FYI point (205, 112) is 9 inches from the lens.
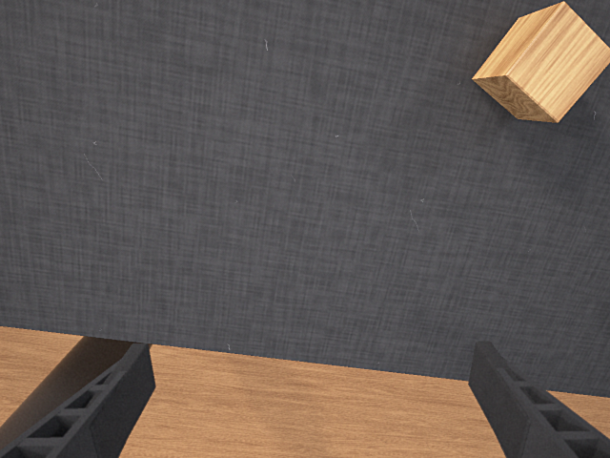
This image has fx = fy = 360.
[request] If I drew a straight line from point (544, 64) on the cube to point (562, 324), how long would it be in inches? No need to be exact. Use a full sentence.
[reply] A string stretched from point (544, 64) on the cube to point (562, 324) would measure 8 inches.
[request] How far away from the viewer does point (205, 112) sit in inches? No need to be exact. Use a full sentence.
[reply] Point (205, 112) is at a depth of 9 inches.
